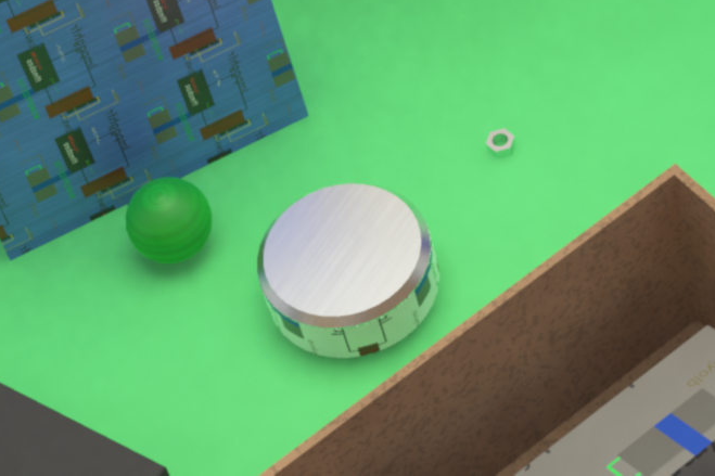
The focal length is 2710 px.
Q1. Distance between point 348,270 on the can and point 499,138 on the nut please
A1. That's roughly 0.12 m.

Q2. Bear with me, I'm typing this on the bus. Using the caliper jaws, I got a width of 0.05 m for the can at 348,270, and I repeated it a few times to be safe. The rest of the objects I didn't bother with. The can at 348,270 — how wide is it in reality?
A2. 0.05 m wide.

